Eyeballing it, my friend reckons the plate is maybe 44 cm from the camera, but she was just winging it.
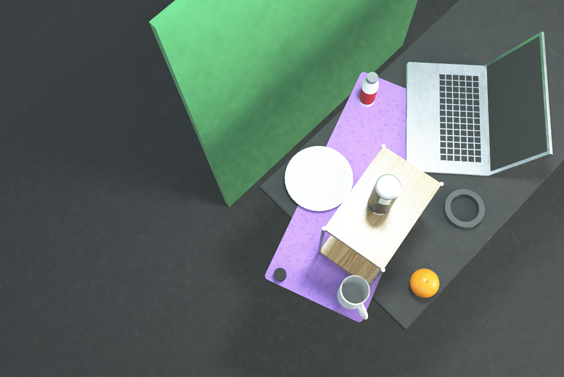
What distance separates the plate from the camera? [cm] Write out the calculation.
Physical size: about 18.4 cm
Edge pixels: (285, 178), (352, 178)
Size in the image = 352 - 285 = 67 px
Focal length: about 580 px
Depth = focal length * physical size / size in the image = 580 * 18.4 / 67 = 159.3 cm
